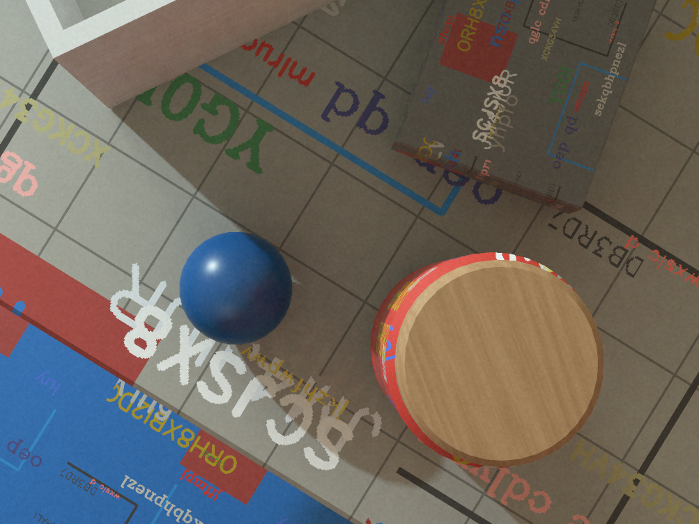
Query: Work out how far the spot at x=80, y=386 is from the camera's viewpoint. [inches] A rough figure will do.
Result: 46 inches
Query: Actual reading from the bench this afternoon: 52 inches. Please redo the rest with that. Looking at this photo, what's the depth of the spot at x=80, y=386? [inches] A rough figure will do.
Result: 52 inches
